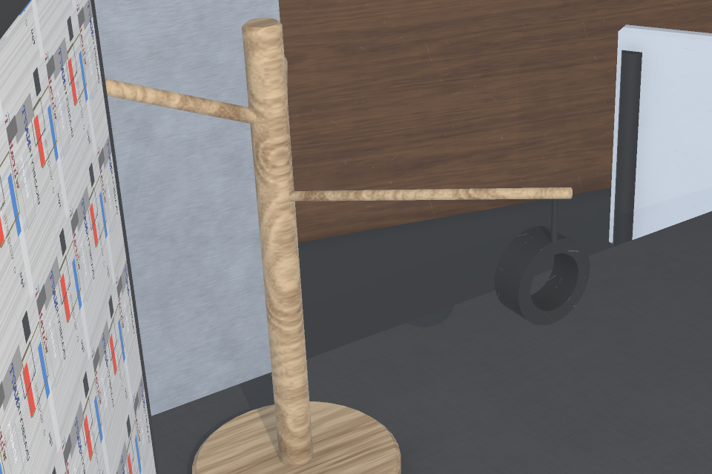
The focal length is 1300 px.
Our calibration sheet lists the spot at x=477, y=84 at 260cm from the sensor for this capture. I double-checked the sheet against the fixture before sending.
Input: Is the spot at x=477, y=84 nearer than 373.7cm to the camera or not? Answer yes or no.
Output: yes
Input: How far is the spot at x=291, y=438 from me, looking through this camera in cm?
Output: 66.6cm
